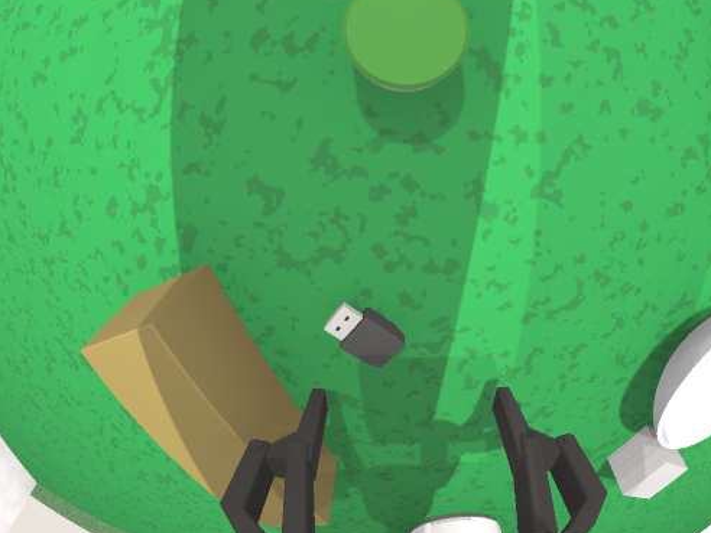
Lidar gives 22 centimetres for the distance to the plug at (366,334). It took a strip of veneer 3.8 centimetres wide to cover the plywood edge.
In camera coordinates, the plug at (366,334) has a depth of 22 centimetres.
